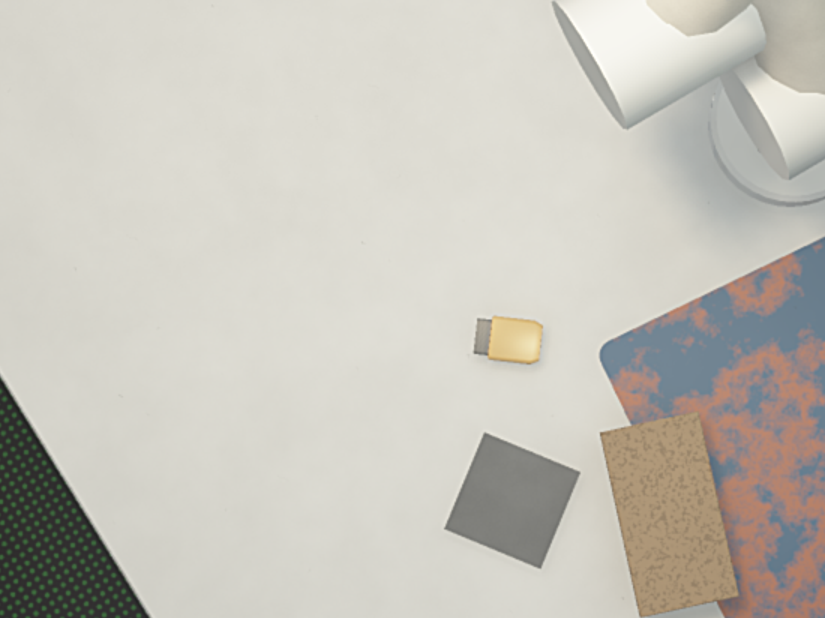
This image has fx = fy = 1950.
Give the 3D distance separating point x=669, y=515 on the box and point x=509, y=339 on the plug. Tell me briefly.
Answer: Roughly 17 cm in a straight line.
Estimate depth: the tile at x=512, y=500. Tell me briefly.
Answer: Depth: 142 cm.
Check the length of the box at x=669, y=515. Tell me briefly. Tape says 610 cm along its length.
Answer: That 610 cm doesn't fit this picture. I'd estimate 13 cm.
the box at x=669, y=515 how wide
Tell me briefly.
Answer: 7 cm, roughly.
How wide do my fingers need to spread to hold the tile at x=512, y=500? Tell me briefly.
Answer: That'd be about 8 cm.
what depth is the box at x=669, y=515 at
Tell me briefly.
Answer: The depth is 139 cm.
